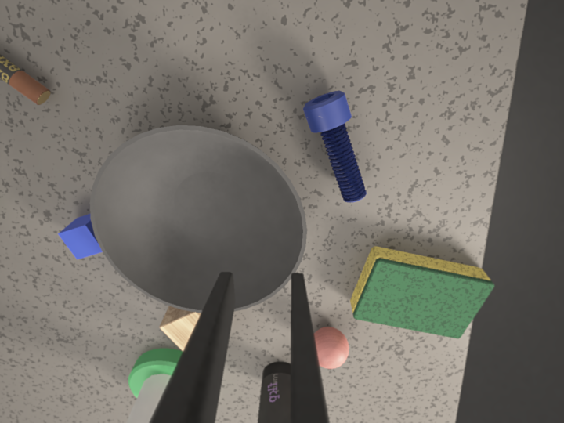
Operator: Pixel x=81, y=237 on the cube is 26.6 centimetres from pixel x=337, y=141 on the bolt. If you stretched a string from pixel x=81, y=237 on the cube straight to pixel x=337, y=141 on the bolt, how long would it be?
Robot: 26.6 centimetres
